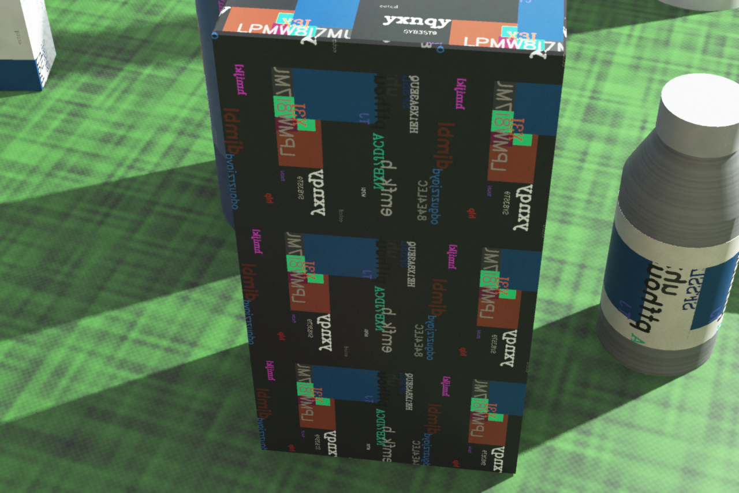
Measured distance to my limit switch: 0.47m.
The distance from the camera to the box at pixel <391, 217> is 0.347m.
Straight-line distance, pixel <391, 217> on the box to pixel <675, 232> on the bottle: 0.115m.
